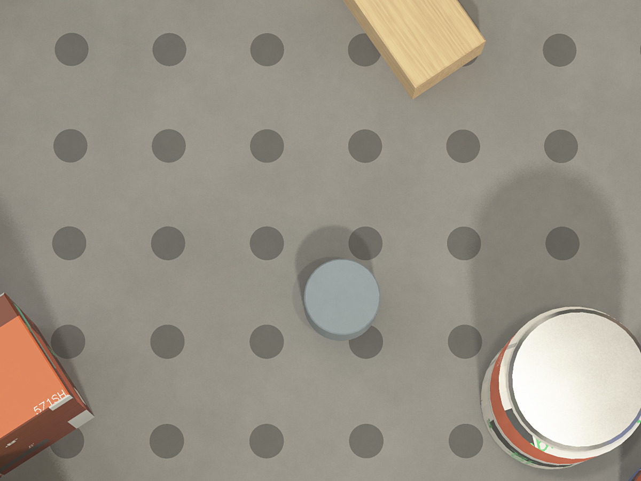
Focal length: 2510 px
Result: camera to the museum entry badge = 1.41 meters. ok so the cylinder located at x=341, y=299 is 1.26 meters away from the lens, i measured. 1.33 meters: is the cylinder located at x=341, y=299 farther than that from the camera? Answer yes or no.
No
